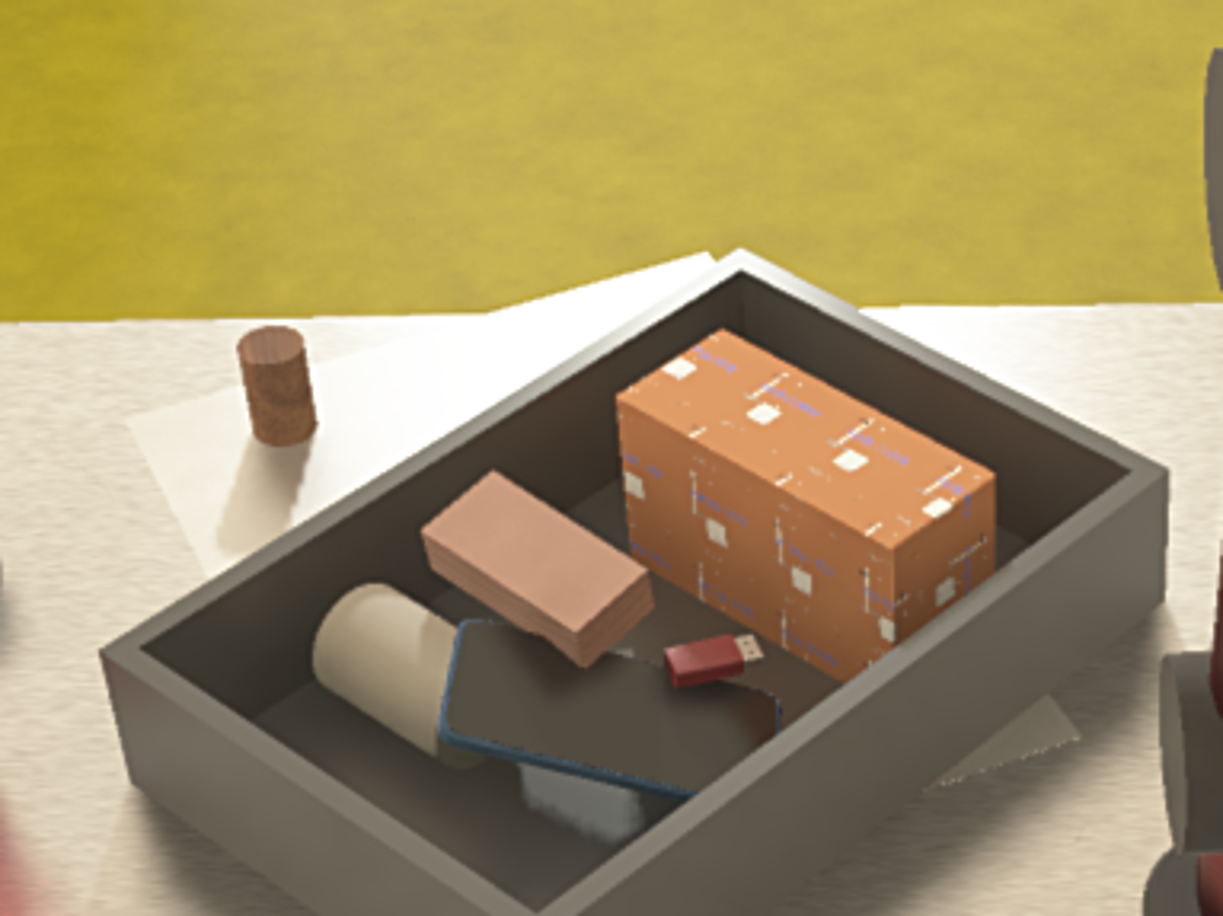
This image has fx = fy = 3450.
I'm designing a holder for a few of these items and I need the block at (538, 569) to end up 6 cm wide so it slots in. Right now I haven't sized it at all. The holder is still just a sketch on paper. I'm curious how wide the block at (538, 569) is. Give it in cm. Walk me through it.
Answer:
Depth ≈ 145.6 cm
Endpoints: (506, 618), (569, 521)
Apparent size = √((569 − 506)² + (618 − 521)²) = 116 px
Physical size = depth × apparent size ÷ focal length = 145.6 × 116 ÷ 3450 = 4.9 cm
